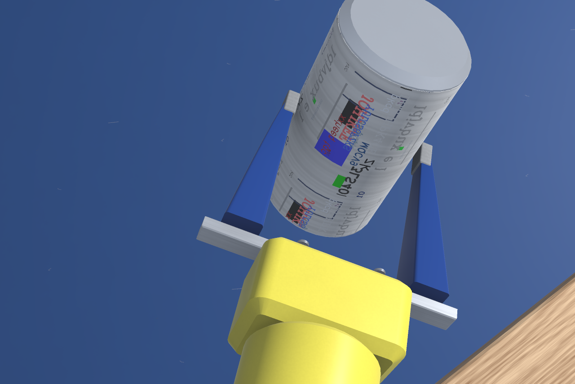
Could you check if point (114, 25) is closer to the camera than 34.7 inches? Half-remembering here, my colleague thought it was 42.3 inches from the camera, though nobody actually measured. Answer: no
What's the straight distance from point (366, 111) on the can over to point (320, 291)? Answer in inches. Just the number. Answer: 3.7
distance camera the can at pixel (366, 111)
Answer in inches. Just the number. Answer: 14.2
